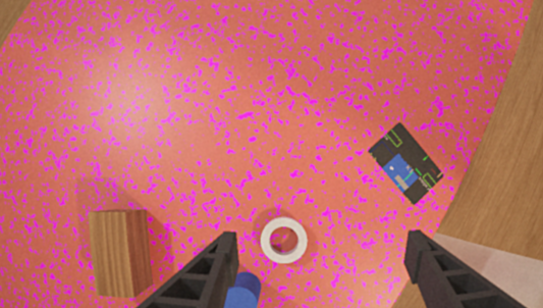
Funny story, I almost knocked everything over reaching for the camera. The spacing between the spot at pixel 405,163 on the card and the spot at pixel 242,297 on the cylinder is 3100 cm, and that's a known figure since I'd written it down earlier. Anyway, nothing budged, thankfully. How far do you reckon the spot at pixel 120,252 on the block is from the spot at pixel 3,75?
32.9 cm
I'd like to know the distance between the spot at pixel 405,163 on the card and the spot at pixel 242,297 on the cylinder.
That 3100 cm doesn't fit this picture. I'd estimate 23.4 cm.
